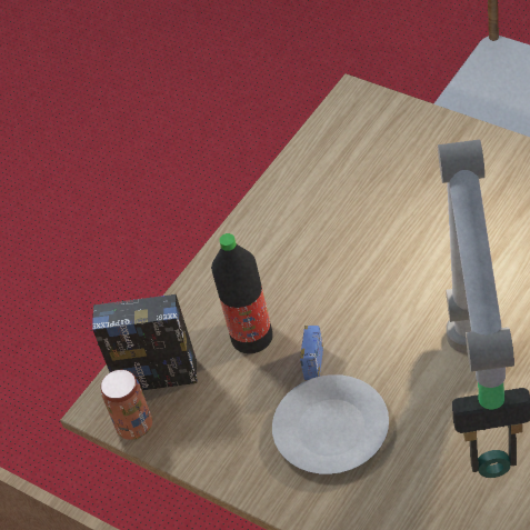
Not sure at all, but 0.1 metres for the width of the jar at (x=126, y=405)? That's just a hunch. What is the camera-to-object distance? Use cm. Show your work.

Actual span ≈ 7.4 cm
Endpoints: (108, 411), (144, 397)
Span in the image = sqrt((144 - 108)^2 + (411 - 397)^2) = 39 px
Focal length ≈ 1430 px
Depth = focal length * actual span / span in the image = 1430 * 7.4 / 39 = 271.3 cm
